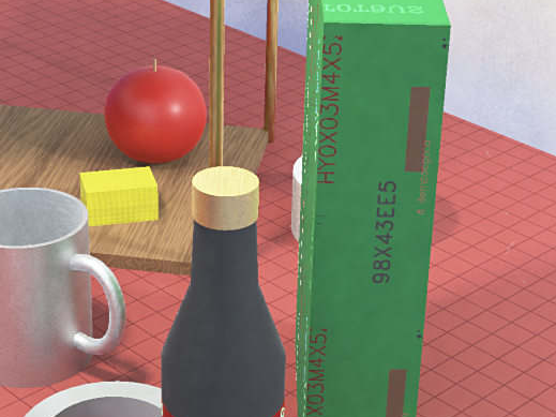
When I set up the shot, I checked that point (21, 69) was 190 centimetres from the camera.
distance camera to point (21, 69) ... 190 centimetres
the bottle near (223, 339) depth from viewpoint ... 92.3 centimetres
